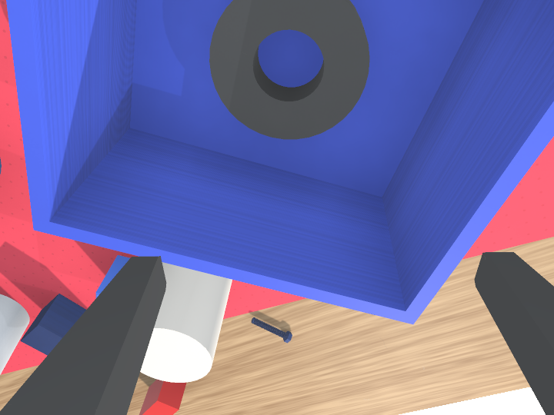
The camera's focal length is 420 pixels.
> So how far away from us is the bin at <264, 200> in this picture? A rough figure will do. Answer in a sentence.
The bin at <264, 200> has a depth from the camera of 21 cm.
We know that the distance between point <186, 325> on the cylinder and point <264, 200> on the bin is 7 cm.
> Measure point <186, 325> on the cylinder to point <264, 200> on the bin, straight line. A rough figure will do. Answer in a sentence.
A string stretched from point <186, 325> on the cylinder to point <264, 200> on the bin would measure 7 cm.
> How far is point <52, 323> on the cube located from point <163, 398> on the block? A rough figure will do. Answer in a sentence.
From point <52, 323> on the cube to point <163, 398> on the block it is 11 cm.
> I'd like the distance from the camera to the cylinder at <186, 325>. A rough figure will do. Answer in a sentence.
The cylinder at <186, 325> sits 20 cm from the camera.
